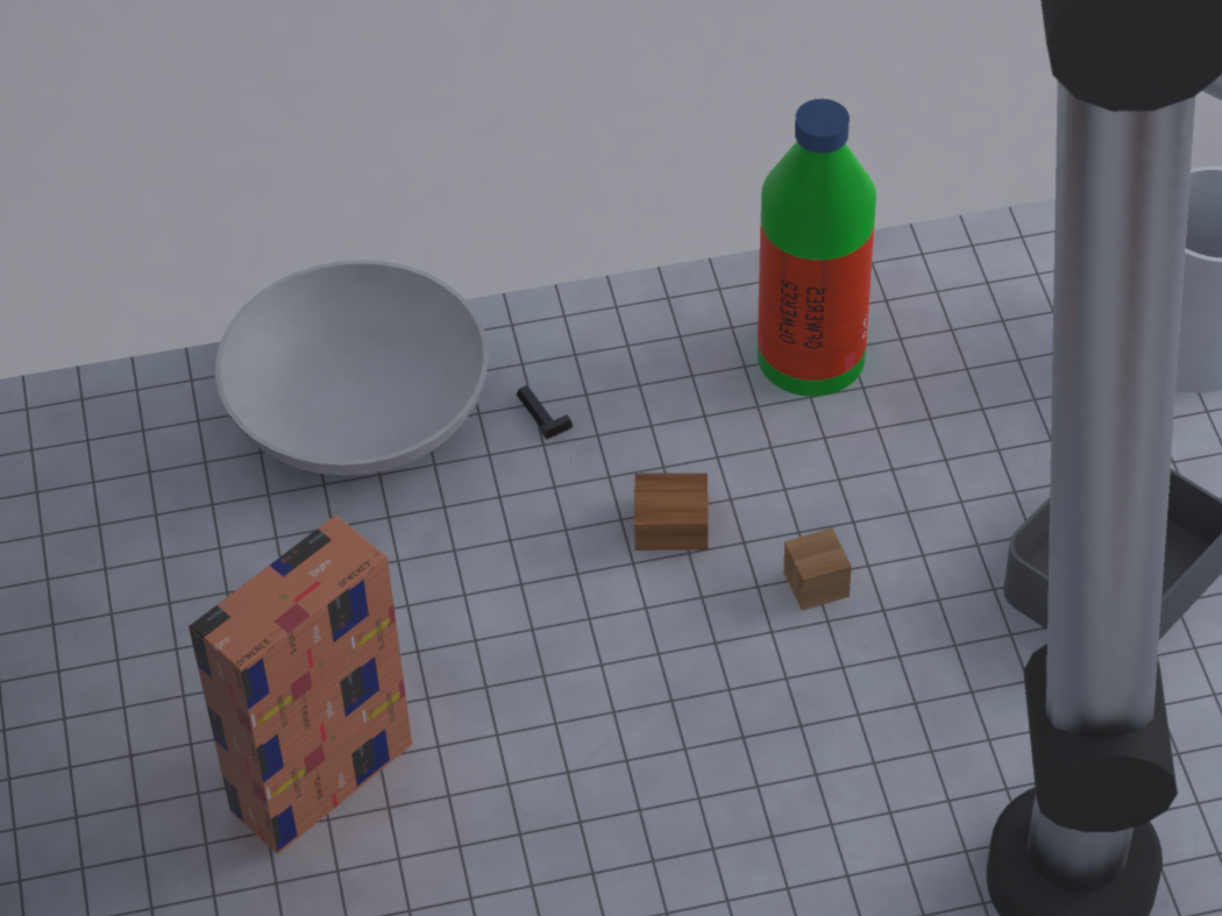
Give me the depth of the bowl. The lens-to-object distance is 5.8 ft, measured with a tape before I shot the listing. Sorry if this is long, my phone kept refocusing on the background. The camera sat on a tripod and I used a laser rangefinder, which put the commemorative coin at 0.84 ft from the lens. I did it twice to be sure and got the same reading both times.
5.8 ft
